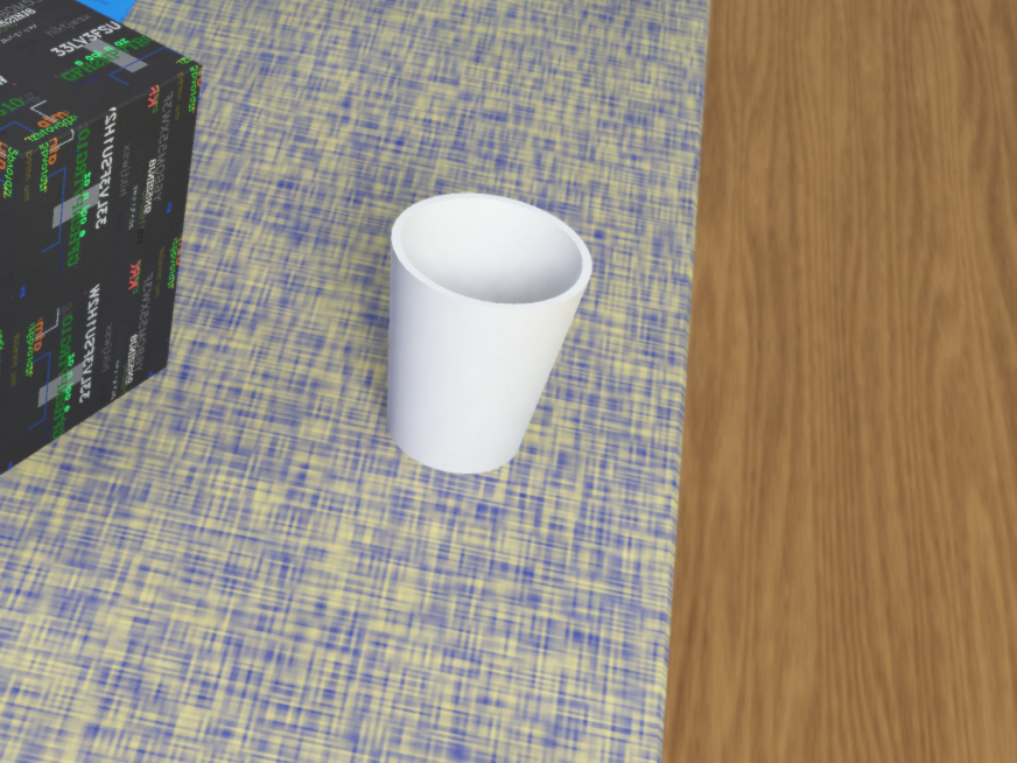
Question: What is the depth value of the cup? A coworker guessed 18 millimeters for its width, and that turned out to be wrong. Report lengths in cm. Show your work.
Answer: Real size ≈ 5.7 cm
Opposite edges: (389, 298), (552, 366)
Apparent size = sqrt((552 - 389)^2 + (366 - 298)^2) = 177 px
Focal length ≈ 2340 px
Distance from the camera = focal length * real size / apparent size = 2340 * 5.7 / 177 = 75.4 cm
